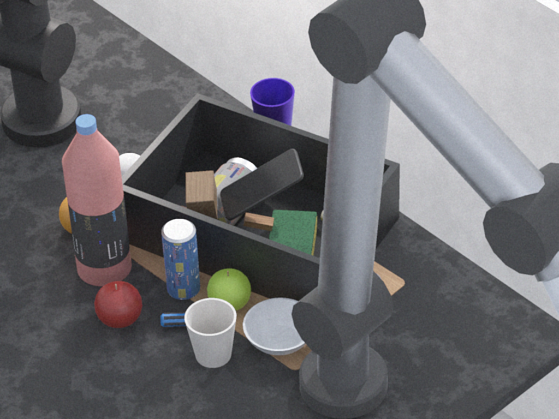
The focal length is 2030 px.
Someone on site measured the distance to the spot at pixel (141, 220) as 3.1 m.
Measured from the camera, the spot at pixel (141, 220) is 3.1 m away.
